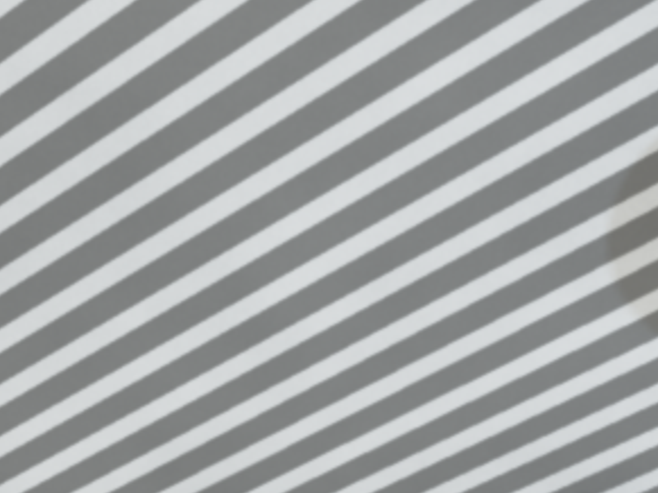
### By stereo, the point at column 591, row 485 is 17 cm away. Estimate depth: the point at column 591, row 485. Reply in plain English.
17 cm.

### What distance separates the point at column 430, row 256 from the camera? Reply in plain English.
15.5 cm from the camera.

